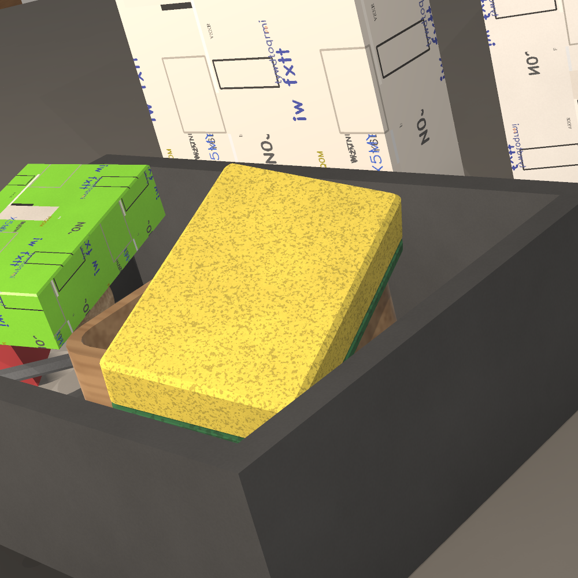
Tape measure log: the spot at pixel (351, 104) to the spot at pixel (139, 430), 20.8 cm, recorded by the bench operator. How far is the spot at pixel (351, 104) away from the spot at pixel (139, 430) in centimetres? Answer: 20.8 cm
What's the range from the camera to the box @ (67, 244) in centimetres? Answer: roughly 38.7 cm
